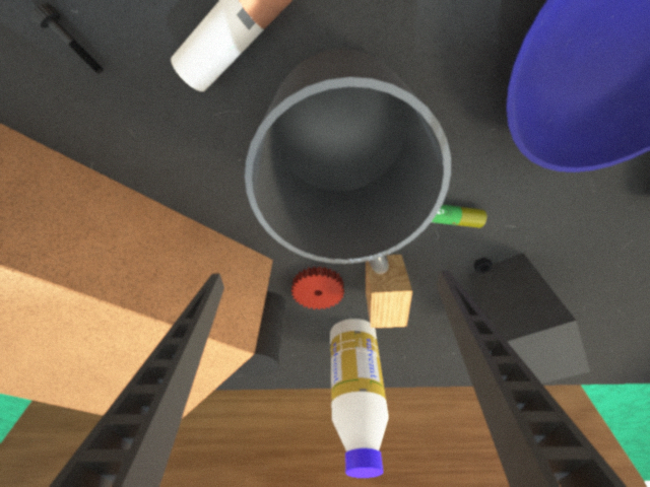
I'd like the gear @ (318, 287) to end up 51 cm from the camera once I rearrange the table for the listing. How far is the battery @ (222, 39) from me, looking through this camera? Somewhere near 14.4 cm.
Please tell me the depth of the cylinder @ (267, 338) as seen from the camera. It's roughly 25.6 cm from the lens.
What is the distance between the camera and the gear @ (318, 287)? Somewhere near 27.5 cm.
